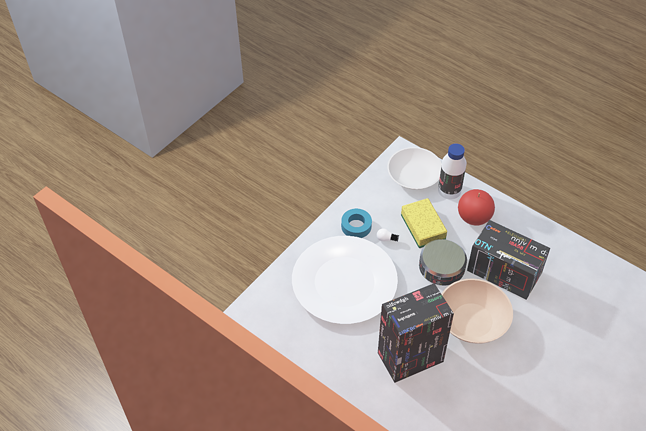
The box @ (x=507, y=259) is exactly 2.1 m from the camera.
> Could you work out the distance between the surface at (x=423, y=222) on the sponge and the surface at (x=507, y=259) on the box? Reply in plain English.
The Euclidean distance from the surface at (x=423, y=222) on the sponge to the surface at (x=507, y=259) on the box measures 0.26 m.
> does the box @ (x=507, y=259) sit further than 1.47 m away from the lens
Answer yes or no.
yes
